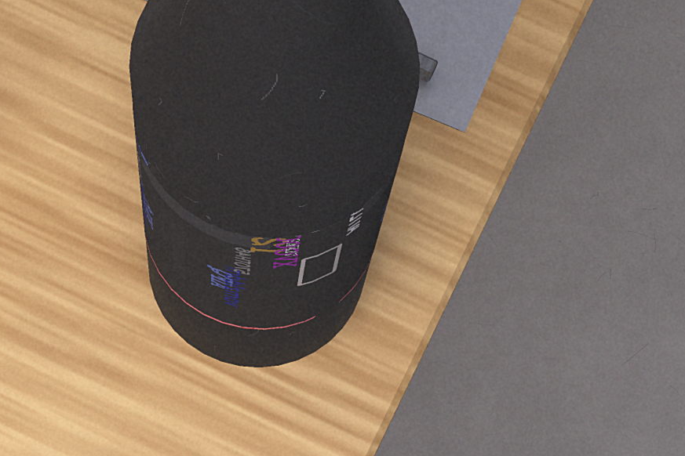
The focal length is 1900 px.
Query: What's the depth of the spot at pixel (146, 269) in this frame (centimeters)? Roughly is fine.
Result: Approximately 52 centimeters
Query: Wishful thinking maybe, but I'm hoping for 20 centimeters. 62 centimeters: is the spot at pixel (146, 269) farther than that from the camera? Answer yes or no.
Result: No
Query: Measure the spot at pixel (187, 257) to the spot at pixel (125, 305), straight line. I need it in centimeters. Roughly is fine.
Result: Approximately 8 centimeters
